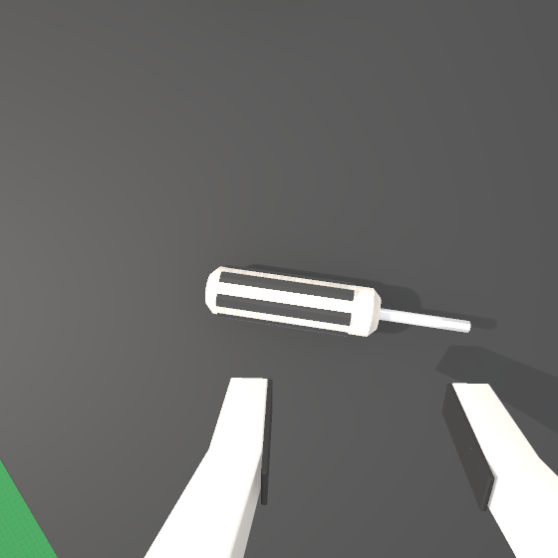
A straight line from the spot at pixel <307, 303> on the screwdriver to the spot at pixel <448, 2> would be 12.8cm long.
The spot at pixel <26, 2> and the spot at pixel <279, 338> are 17.3cm apart.
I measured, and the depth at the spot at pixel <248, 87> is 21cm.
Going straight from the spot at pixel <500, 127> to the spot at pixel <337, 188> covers 6.9cm.
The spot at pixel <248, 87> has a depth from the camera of 21cm.
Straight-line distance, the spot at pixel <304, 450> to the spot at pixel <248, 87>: 15.2cm.
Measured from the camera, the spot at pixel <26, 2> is 21.9cm away.
